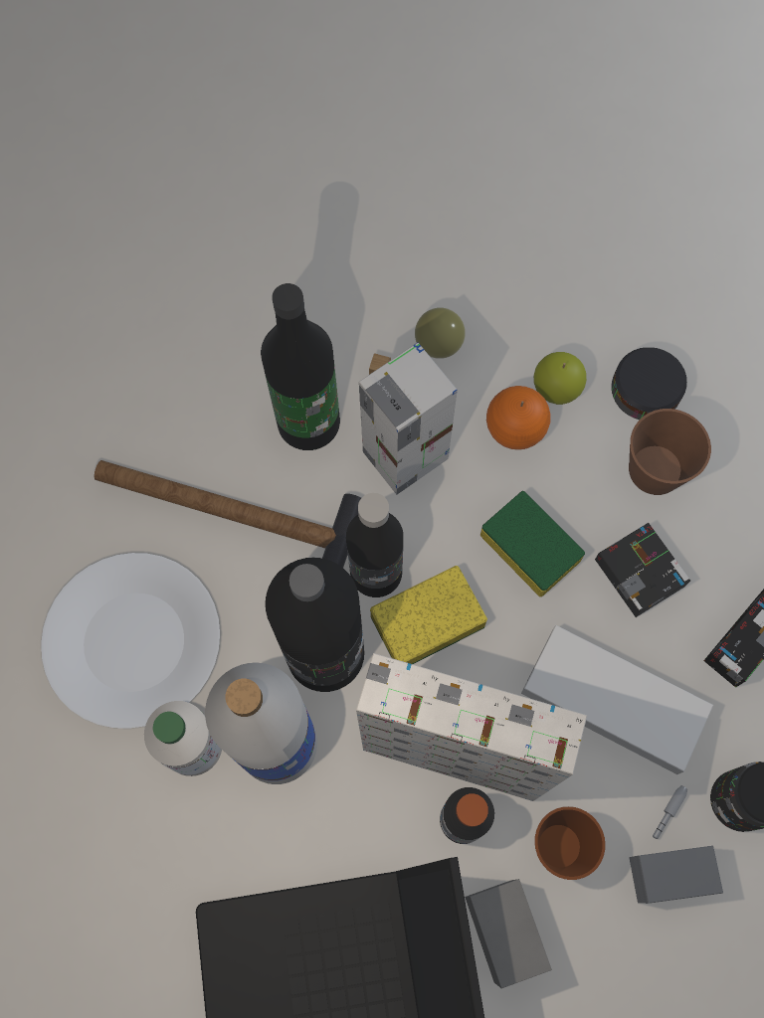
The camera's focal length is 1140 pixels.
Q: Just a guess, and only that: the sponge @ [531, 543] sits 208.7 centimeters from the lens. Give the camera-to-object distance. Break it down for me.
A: Physical size ≈ 7.3 cm
Opposite edges: (508, 565), (554, 521)
Size in pixels = √((554 − 508)² + (565 − 521)²) = 64 px
Depth = focal length × physical size / size in pixels = 1140 × 7.3 / 64 = 130.0 cm
